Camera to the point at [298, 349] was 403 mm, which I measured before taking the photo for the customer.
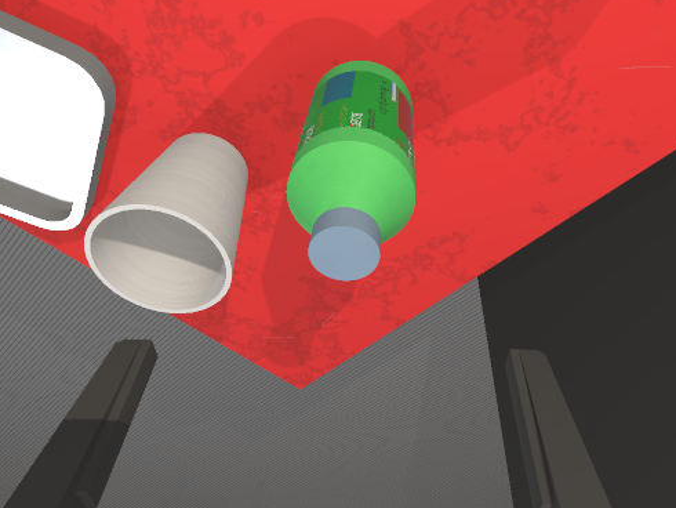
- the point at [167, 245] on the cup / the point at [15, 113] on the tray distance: 103 mm
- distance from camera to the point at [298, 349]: 403 mm
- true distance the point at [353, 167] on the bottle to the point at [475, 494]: 2063 mm
